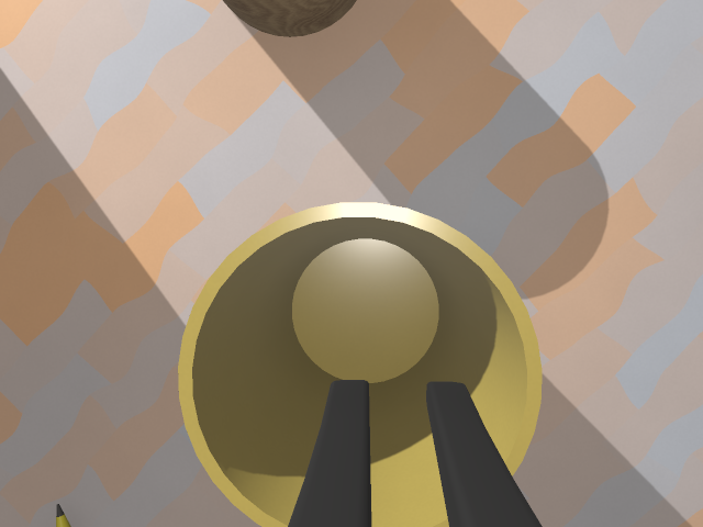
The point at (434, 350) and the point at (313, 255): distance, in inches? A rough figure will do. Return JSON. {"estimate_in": 2}
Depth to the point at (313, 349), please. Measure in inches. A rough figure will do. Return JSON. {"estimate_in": 9}
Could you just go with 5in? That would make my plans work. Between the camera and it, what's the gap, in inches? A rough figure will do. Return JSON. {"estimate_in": 9}
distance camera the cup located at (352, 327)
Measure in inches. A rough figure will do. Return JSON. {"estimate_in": 9}
